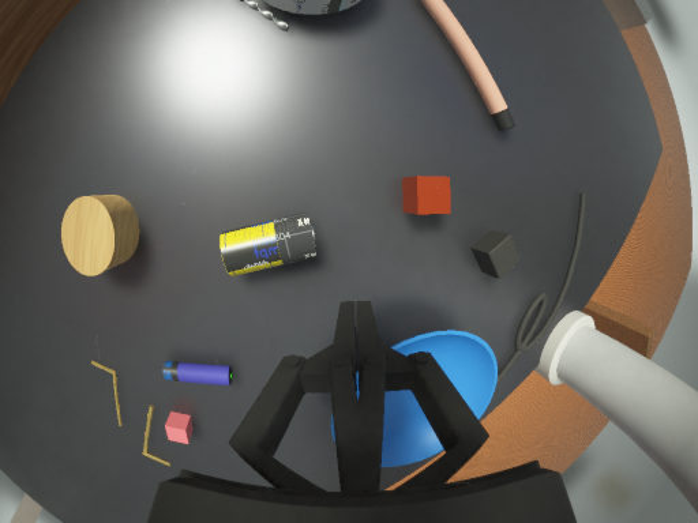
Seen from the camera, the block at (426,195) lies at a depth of 15.6 centimeters.
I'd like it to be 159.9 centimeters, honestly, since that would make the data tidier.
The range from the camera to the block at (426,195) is 15.6 centimeters.
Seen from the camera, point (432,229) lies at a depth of 18.6 centimeters.
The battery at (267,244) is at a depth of 14.1 centimeters.
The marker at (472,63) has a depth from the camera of 15.2 centimeters.
